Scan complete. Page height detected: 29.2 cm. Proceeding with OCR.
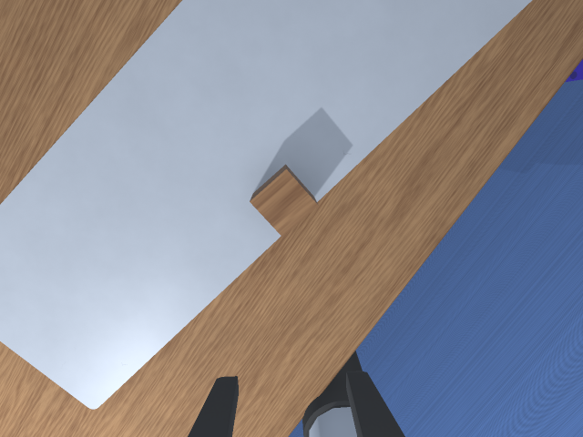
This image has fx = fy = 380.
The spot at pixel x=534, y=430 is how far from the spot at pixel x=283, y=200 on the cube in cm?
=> 53.7 cm
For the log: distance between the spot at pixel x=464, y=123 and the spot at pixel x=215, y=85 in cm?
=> 24.5 cm
